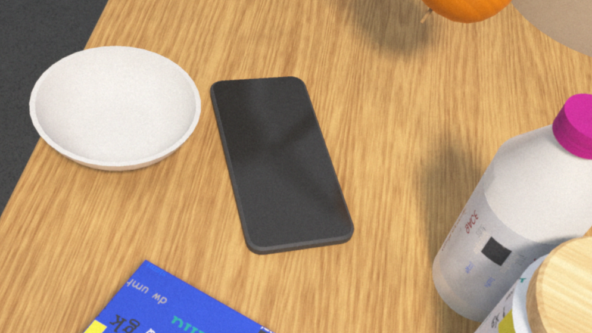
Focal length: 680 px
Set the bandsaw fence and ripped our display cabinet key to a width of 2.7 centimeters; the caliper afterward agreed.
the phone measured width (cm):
7
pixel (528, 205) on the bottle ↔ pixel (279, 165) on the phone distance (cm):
17.8
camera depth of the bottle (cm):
33.2
